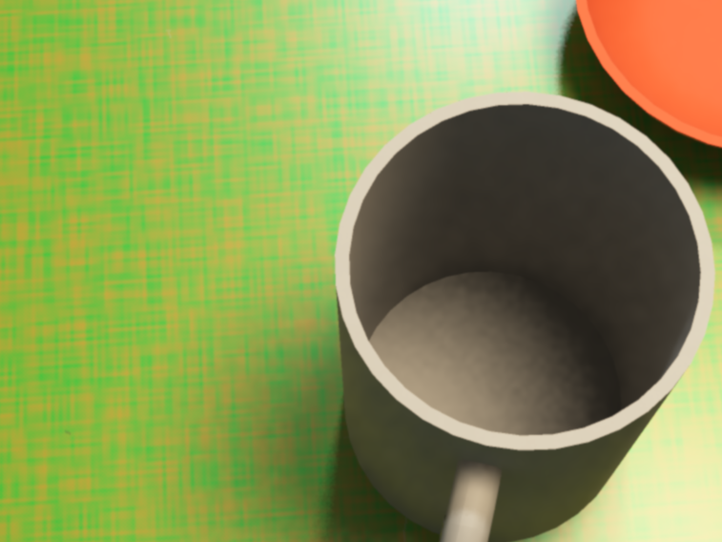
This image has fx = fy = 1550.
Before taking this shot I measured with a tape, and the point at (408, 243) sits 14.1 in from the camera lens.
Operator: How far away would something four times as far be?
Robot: That comes to 56.4 in.
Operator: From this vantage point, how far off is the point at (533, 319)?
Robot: 15.5 in from the camera.
